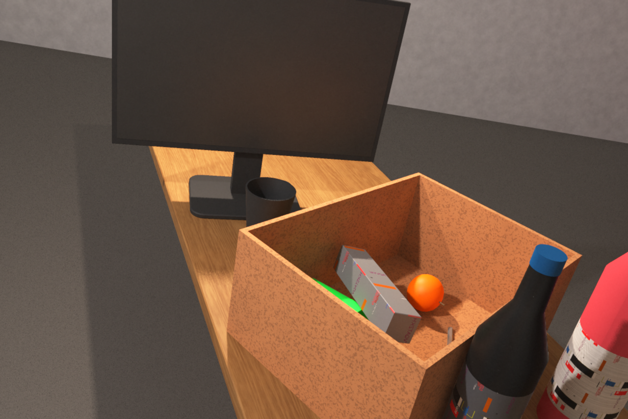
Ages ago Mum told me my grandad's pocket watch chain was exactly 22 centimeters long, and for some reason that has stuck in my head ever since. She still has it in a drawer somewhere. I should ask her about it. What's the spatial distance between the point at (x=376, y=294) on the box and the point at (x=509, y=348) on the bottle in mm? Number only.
225
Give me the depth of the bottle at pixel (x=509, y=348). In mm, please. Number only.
565
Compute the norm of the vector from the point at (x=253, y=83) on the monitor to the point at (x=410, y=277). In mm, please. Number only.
453
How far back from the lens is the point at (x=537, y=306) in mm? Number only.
555
